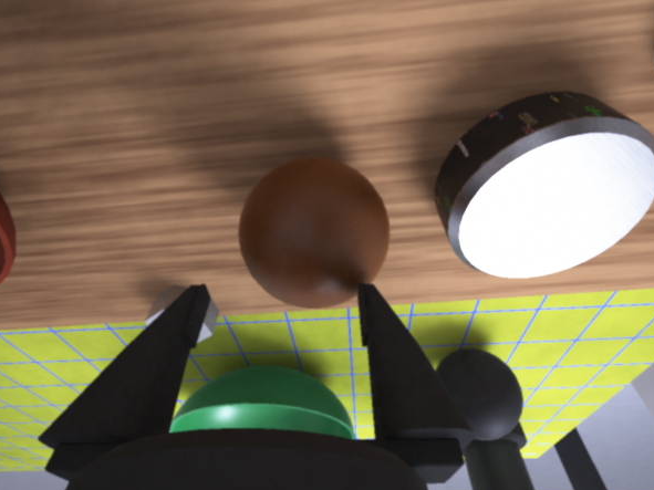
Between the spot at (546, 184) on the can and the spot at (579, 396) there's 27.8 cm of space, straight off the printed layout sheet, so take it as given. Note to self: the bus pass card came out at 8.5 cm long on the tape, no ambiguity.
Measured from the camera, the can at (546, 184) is 10.3 cm away.
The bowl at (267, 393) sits 19.8 cm from the camera.
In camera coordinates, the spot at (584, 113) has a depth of 9.3 cm.
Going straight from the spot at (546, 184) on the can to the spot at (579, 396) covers 27.8 cm.
